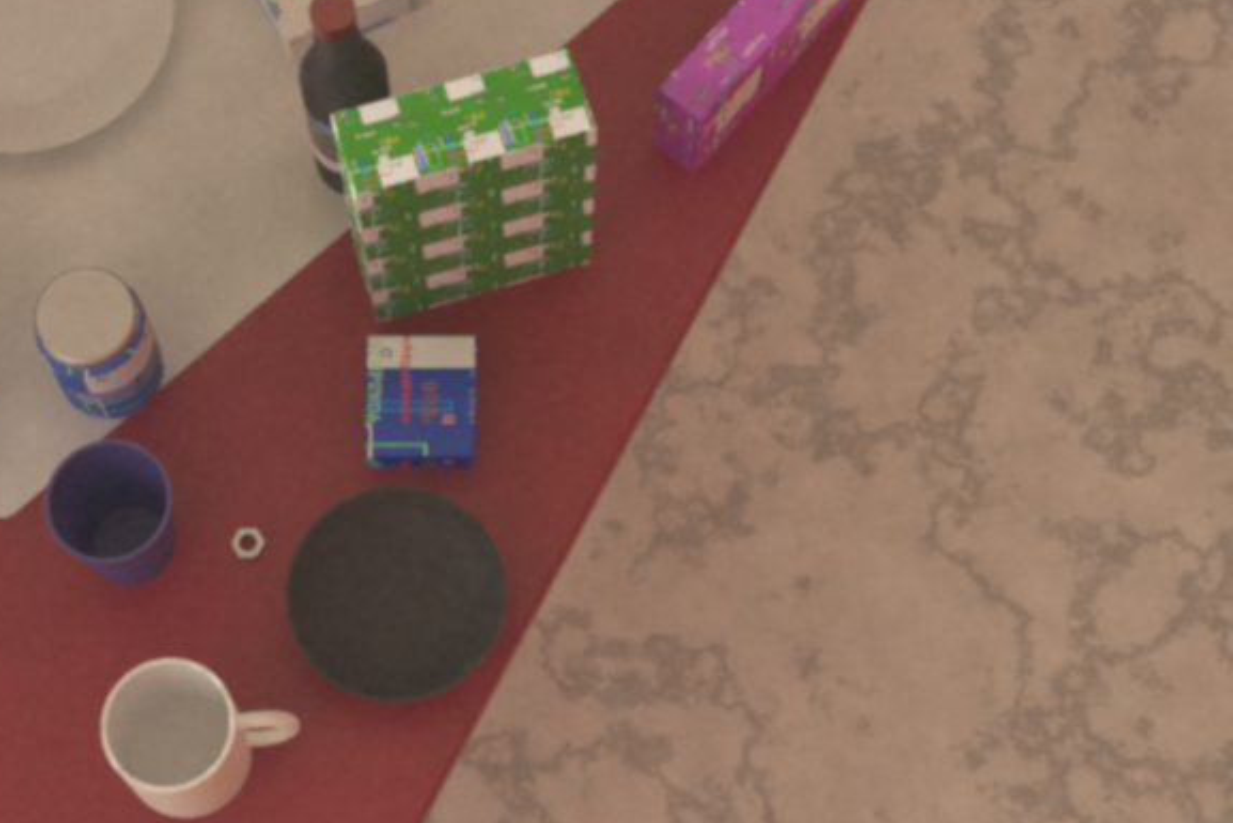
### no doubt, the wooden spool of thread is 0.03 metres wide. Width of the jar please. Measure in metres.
0.07 metres

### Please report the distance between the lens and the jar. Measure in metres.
1.64 metres

